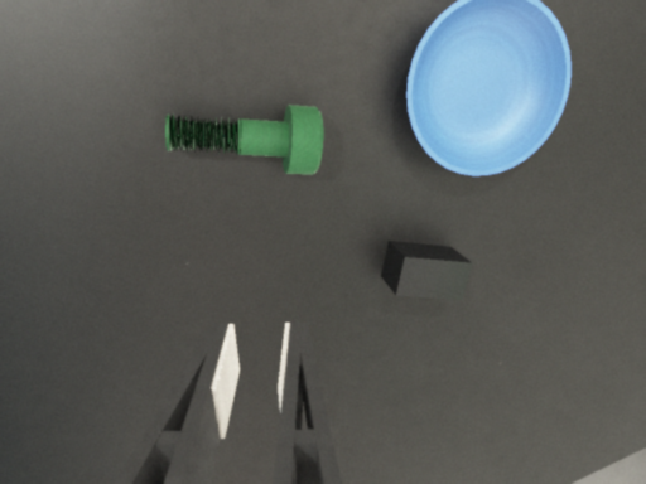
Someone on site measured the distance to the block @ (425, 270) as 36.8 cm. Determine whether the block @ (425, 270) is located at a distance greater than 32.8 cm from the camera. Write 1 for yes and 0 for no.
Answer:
1
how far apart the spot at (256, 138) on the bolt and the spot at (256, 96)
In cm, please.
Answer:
About 4.2 cm
